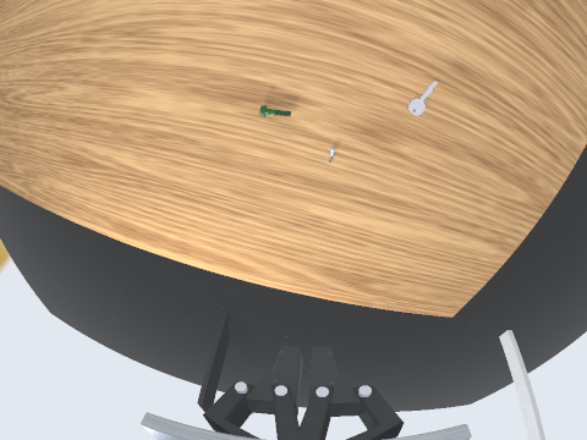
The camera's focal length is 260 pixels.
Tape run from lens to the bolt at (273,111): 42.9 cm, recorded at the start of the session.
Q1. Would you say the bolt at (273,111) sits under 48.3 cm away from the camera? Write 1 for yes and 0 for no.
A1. 1

